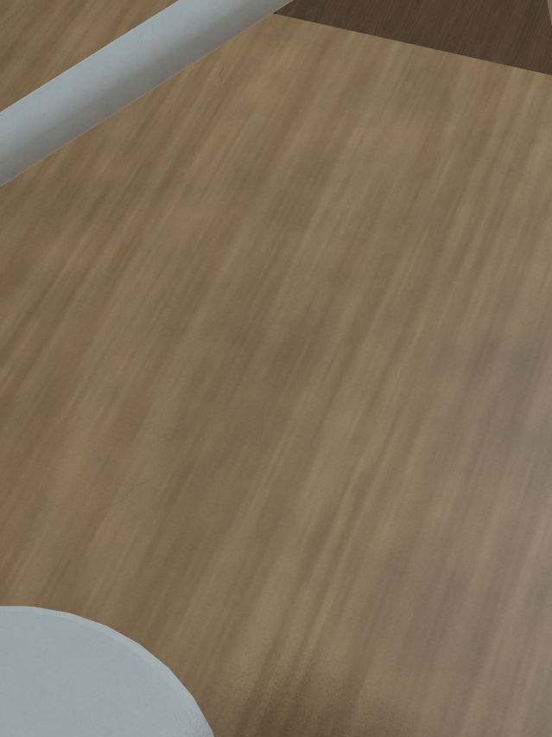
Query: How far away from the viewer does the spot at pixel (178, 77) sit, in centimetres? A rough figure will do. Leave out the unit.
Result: 72
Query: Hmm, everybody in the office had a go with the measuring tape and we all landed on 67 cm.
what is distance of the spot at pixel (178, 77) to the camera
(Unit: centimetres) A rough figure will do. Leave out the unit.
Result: 67
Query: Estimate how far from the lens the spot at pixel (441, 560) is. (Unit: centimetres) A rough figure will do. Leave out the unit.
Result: 50
